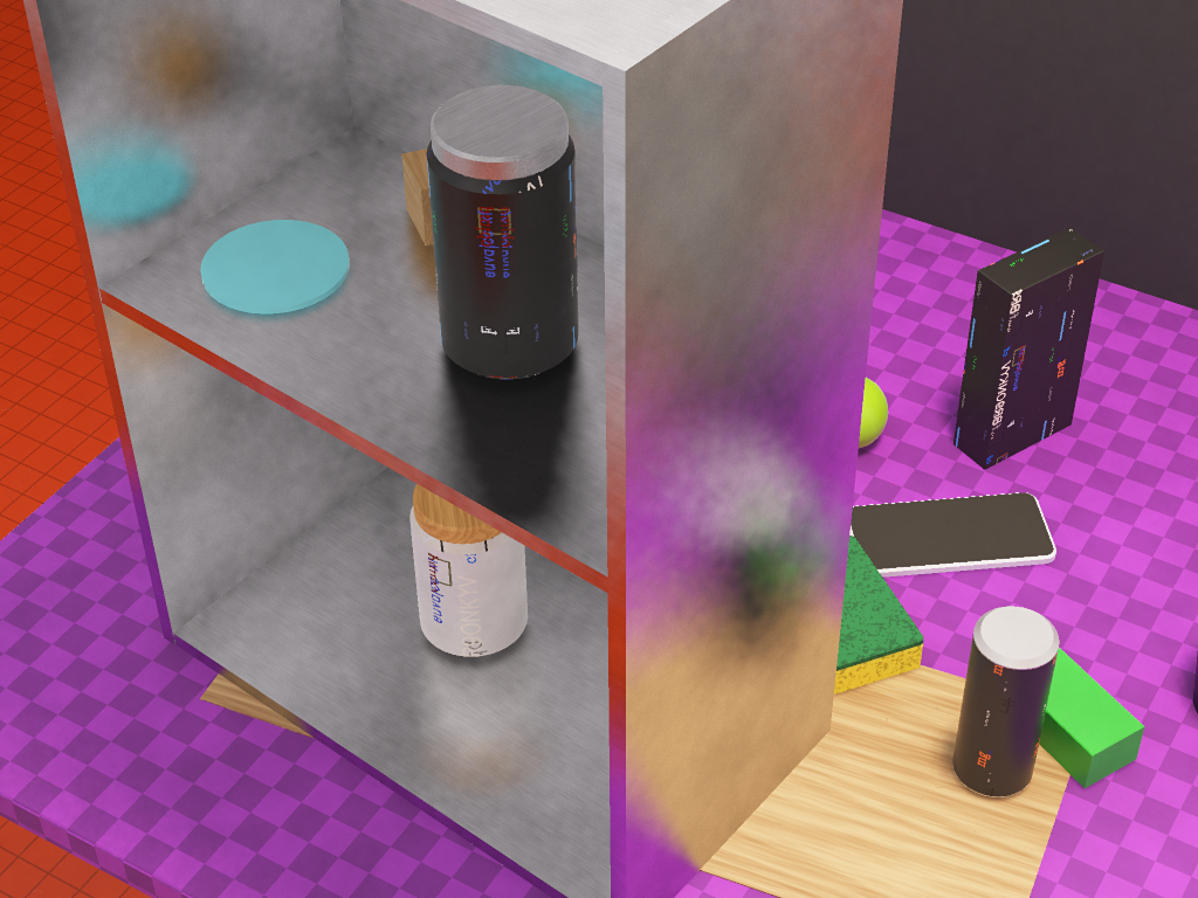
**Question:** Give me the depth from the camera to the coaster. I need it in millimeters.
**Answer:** 1270

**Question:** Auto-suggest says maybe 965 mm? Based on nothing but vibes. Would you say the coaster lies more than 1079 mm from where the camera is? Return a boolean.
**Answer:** True

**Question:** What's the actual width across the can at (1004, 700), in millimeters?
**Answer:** 52

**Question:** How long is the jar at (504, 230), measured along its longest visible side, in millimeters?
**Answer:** 165

